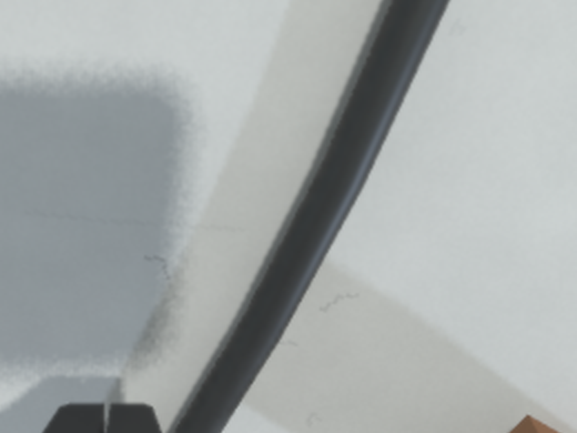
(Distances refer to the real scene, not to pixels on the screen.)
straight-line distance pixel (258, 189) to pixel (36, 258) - 0.04 meters.
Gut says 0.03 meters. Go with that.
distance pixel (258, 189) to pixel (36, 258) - 0.04 meters.
